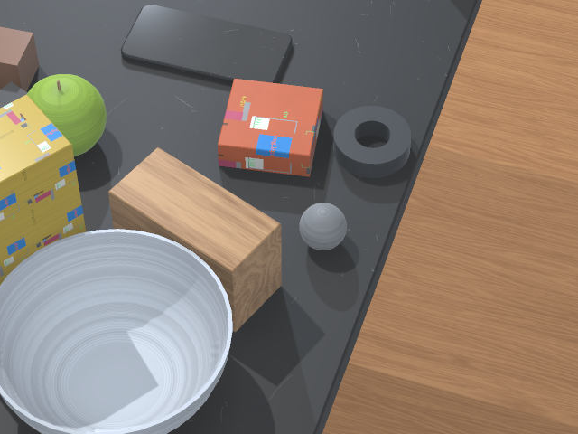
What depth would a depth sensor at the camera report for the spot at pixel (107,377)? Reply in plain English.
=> 1.27 m from the camera.
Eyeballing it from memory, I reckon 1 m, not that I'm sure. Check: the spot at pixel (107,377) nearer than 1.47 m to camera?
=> Yes.
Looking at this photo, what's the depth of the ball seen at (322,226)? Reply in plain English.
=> I'd estimate 1.33 m.
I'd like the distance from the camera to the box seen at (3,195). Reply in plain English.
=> Roughly 1.19 m from the viewpoint.
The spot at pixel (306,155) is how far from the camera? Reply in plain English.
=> It's 1.38 m away.
